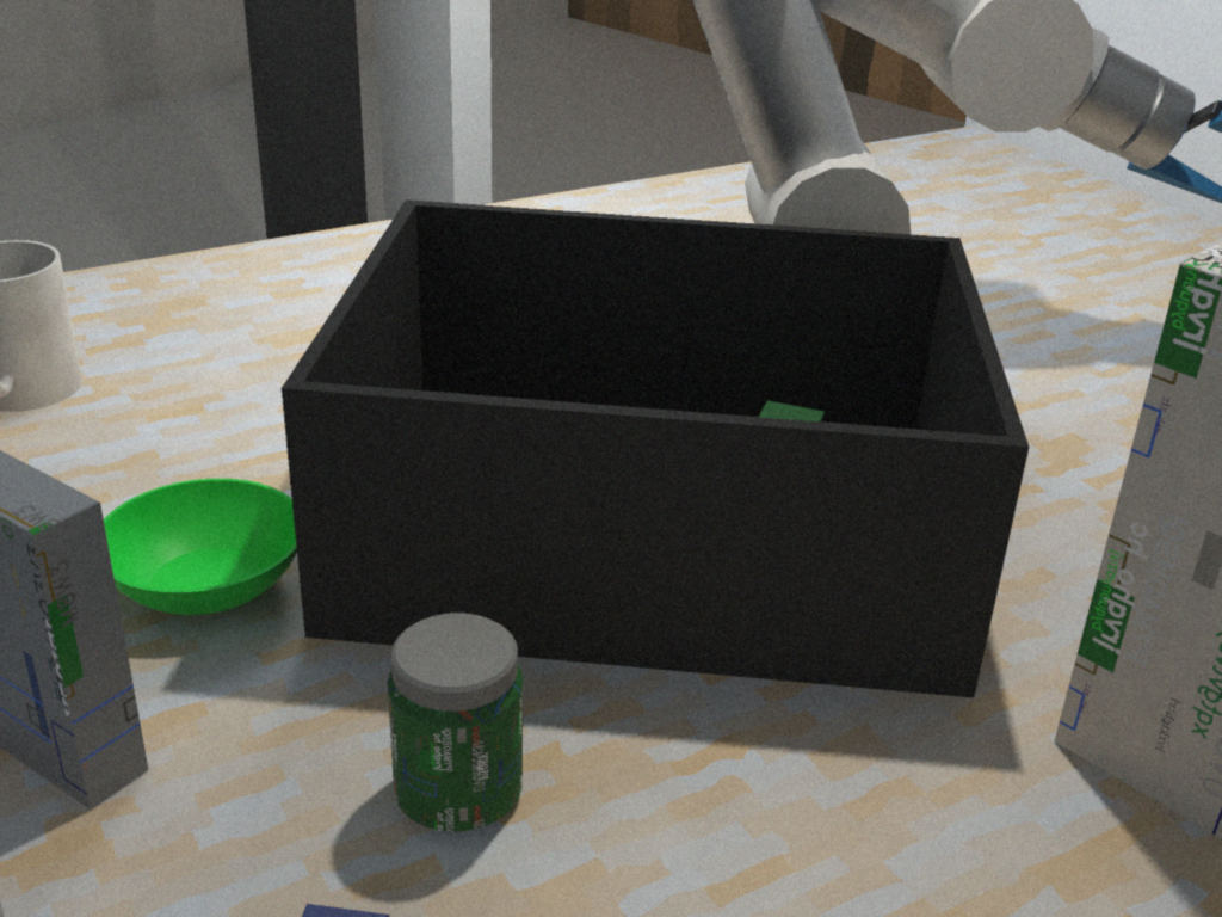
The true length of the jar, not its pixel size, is 108 mm.
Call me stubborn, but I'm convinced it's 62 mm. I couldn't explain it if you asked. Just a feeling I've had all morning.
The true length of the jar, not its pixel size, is 108 mm.
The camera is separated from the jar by 658 mm.
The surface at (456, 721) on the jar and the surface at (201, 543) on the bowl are 320 mm apart.
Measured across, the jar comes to 65 mm.
